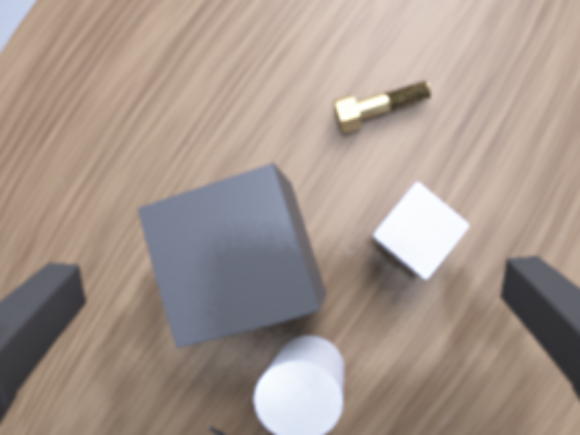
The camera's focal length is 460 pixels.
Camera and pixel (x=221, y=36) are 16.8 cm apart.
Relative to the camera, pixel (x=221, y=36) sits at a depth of 16.8 cm.
